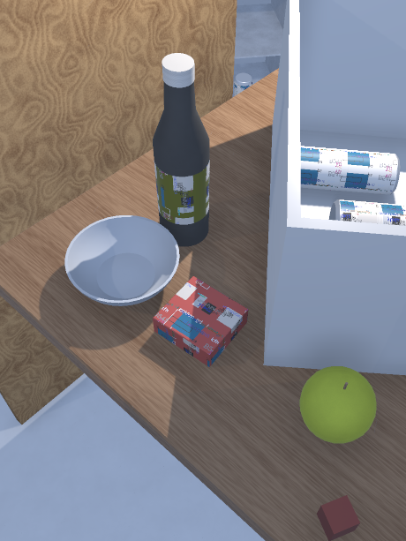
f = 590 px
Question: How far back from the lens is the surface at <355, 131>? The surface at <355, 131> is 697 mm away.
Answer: 697 mm

